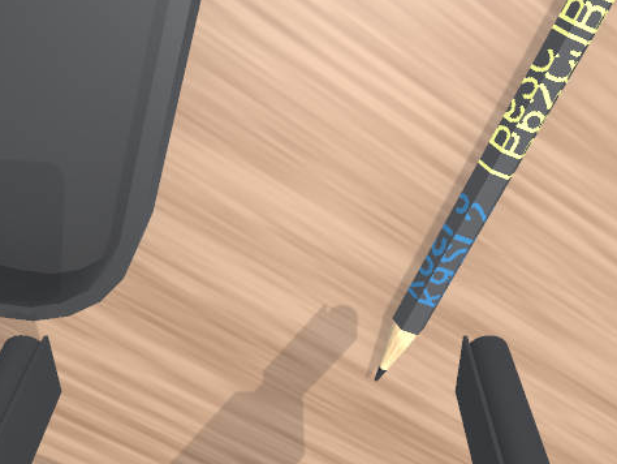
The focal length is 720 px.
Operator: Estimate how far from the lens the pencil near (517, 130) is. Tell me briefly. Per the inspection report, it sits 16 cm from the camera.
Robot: 16 cm, going by the figure you gave.
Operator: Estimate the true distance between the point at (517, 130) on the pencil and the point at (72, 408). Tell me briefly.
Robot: Straight line: 14.8 cm.
